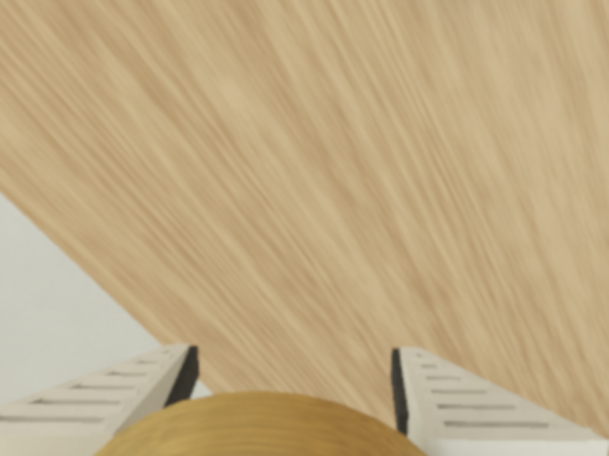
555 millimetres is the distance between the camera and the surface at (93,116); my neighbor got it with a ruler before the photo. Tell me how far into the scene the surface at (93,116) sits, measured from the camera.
555 millimetres
